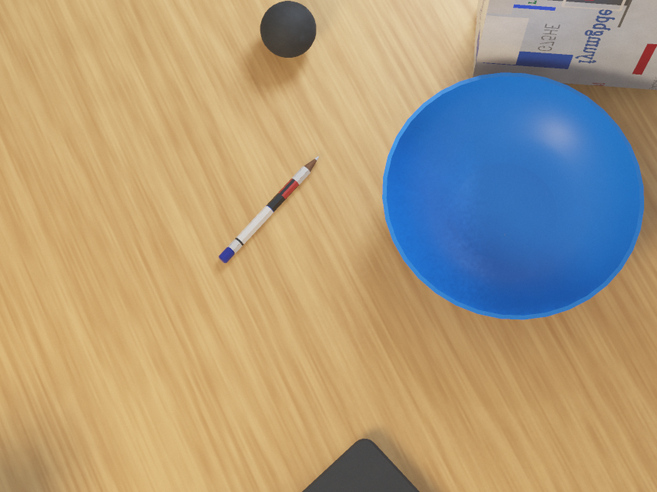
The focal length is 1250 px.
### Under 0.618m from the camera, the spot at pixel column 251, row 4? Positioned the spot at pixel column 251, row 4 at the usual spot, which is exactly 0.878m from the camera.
No.

